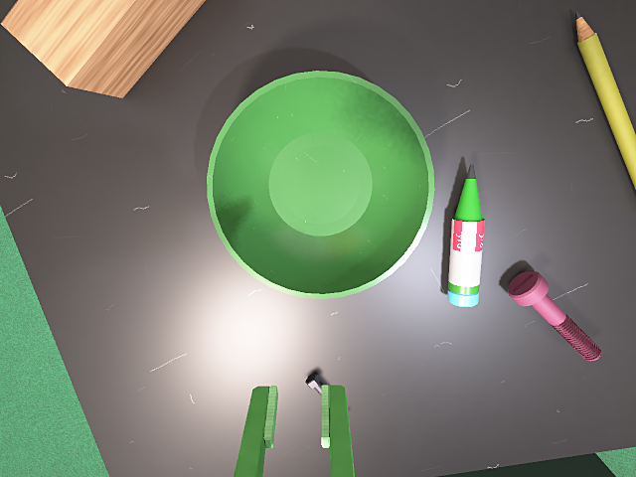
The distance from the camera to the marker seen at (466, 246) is 23.2 centimetres.
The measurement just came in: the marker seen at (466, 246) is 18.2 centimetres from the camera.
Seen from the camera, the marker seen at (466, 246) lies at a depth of 18.2 centimetres.
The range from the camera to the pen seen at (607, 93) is 17.2 centimetres.
